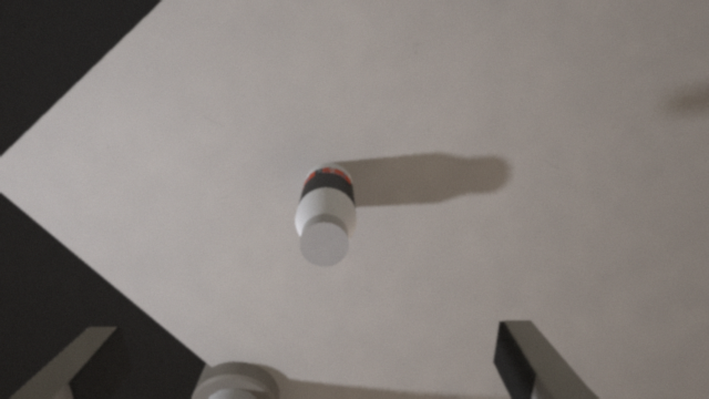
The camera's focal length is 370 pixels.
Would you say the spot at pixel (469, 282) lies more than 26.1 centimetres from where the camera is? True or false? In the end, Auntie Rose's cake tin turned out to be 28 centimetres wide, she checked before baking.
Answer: true
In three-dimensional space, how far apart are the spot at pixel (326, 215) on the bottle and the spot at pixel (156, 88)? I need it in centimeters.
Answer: 18.2 centimetres
